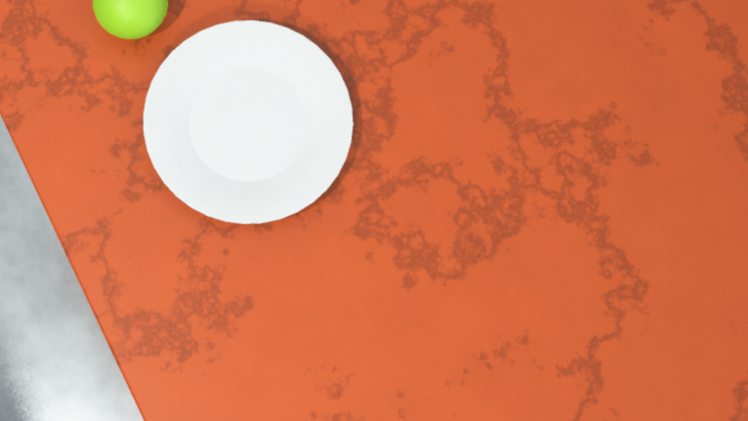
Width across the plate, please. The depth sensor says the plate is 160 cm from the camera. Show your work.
Depth = 160.0 cm, as given
Endpoints: (144, 122), (352, 122)
Size in the image = 352 - 144 = 208 px
Focal length ≈ 1480 px
Physical size = depth · size in the image / focal length = 160.0 · 208 / 1480 = 22.5 cm
